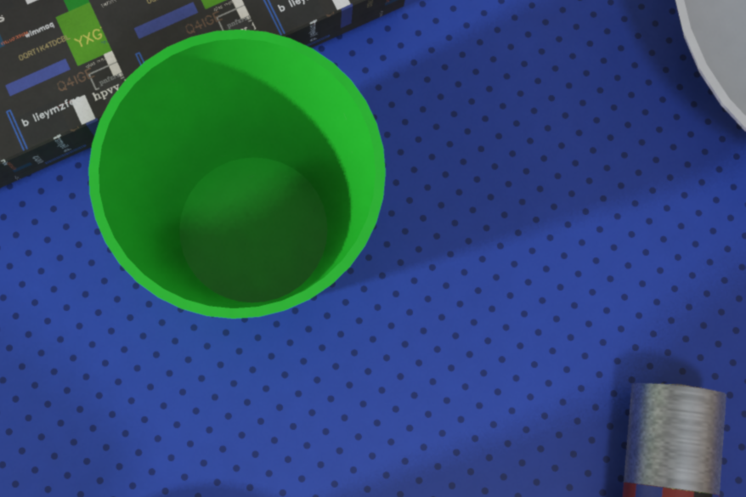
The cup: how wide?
Close to 0.09m.
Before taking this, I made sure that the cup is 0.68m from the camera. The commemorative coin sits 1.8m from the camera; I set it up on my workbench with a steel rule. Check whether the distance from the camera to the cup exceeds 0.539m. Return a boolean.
true
